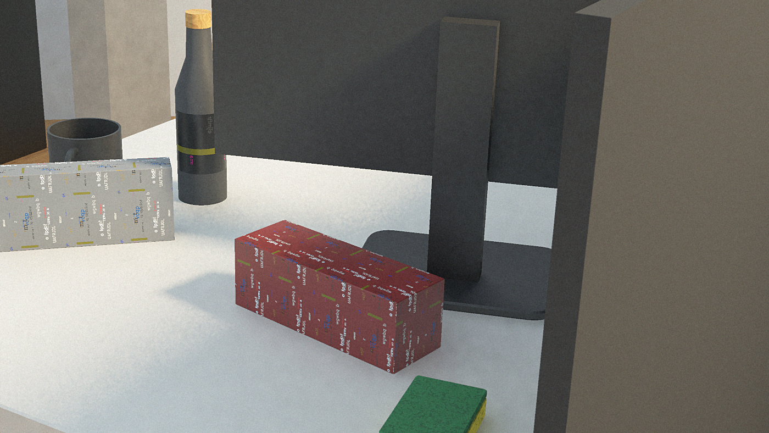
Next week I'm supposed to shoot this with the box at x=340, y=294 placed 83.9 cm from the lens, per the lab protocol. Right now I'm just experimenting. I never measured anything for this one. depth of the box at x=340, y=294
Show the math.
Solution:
Physical size ≈ 9.8 cm
Endpoints: (319, 341), (354, 245)
Size in pixels = √((354 − 319)² + (341 − 245)²) = 102 px
Focal length ≈ 1140 px
Depth = focal length × physical size ÷ size in pixels = 1140 × 9.8 ÷ 102 = 109.5 cm
